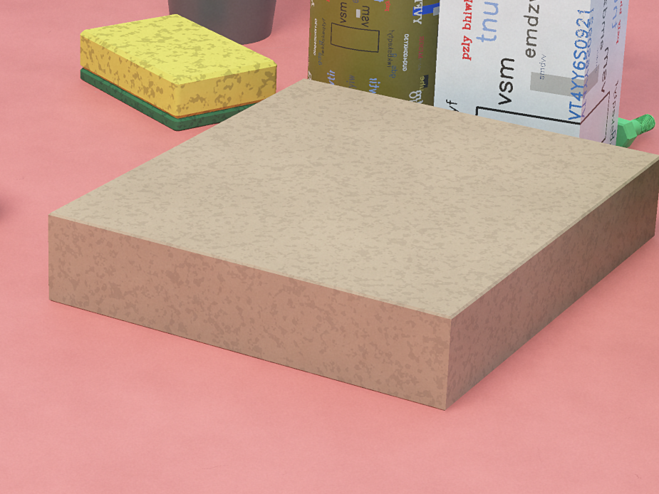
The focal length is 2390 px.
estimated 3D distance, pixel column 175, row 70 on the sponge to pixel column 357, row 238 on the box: 23.9 cm.
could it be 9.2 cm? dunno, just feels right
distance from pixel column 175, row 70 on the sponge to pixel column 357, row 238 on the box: 23.9 cm.
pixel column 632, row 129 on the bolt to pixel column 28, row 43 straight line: 31.9 cm.
